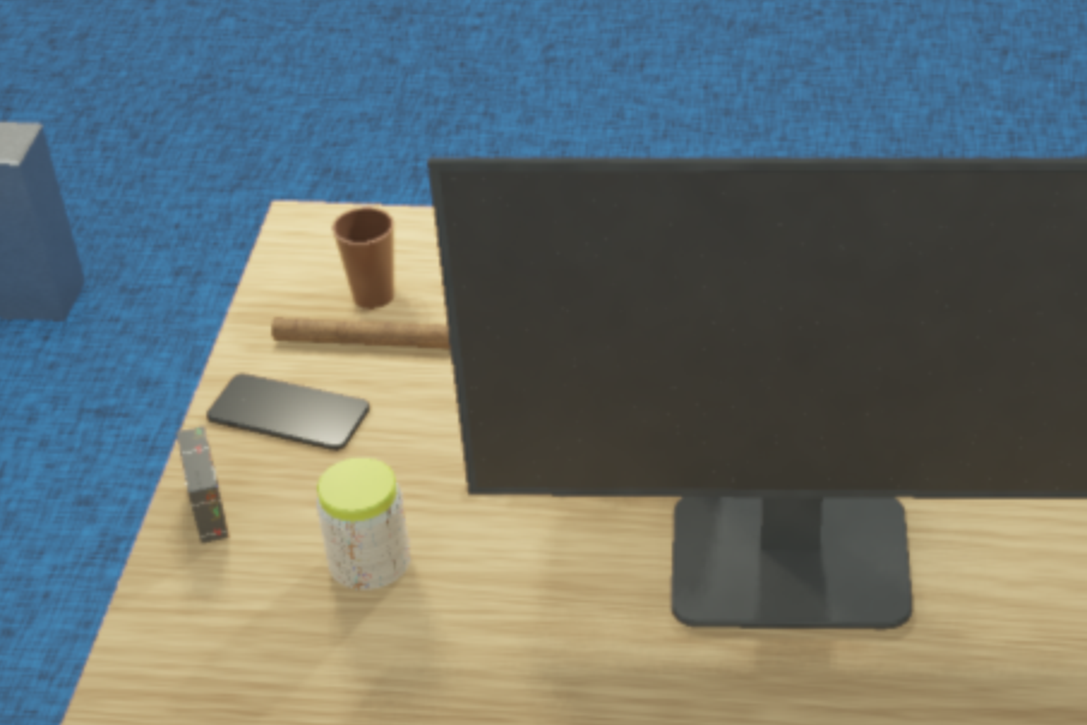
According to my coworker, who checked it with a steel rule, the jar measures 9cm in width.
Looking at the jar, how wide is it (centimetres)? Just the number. 9
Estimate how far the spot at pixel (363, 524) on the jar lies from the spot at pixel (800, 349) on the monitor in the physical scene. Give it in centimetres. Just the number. 53
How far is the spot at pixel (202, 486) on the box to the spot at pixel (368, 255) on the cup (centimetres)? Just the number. 44
